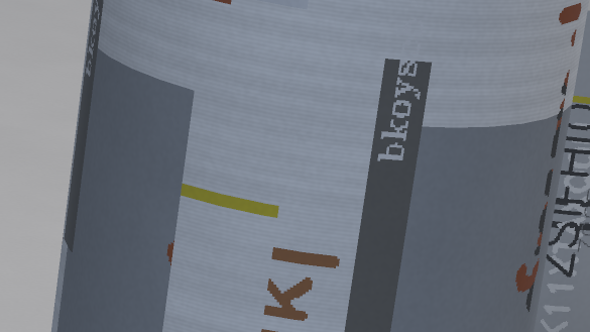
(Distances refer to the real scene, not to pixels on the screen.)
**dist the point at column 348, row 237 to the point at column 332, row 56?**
approximately 0.9 inches

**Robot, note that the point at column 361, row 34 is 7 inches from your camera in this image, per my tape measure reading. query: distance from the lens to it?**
7 inches

